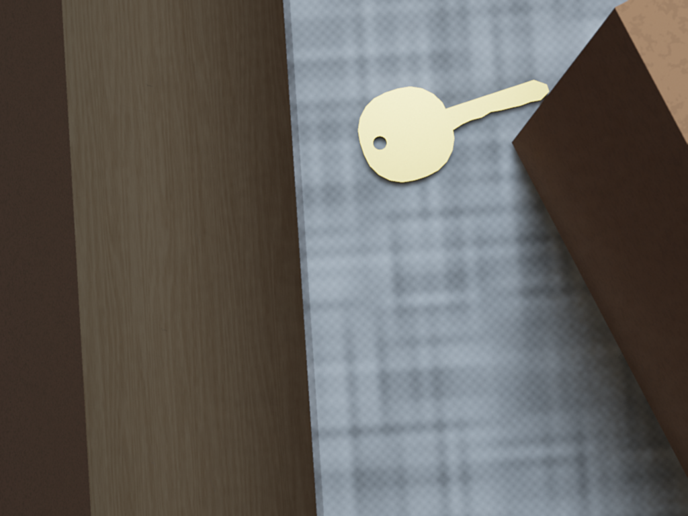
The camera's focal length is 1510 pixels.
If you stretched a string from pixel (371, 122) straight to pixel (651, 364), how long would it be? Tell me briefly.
Estimated: 0.103 metres.
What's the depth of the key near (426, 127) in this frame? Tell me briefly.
The camera is 0.423 metres from the key near (426, 127).
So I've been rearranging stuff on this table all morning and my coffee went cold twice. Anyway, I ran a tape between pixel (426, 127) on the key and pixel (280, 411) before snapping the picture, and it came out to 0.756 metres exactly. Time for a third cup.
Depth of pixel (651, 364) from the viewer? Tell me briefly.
It's 0.388 metres away.
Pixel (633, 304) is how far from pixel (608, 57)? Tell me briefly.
I get 0.108 metres.
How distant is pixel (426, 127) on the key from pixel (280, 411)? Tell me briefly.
You said it's 0.756 metres.
